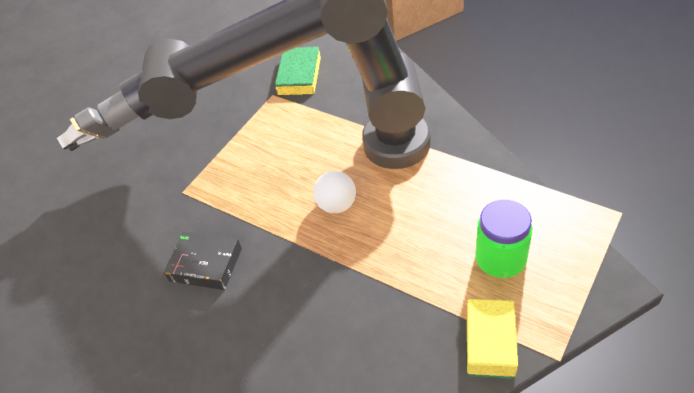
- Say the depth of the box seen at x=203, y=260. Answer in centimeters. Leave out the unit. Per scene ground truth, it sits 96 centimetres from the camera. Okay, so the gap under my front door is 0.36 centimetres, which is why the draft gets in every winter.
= 96
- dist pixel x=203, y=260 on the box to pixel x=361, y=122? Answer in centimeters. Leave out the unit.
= 38.2
